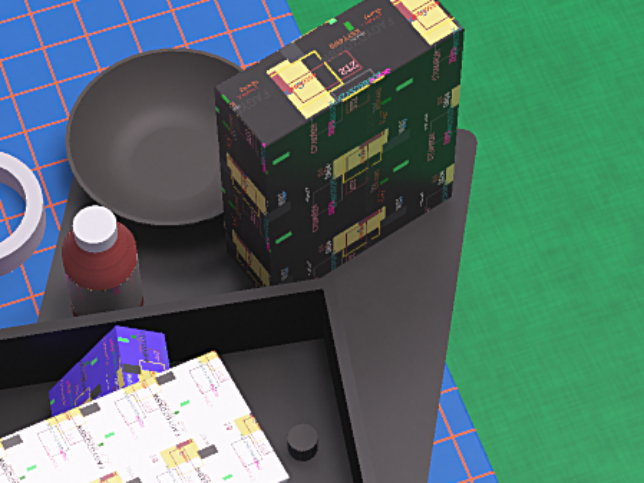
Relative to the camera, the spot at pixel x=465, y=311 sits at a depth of 9.2 ft.
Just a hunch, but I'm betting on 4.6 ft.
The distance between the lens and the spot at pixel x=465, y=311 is 9.2 ft.
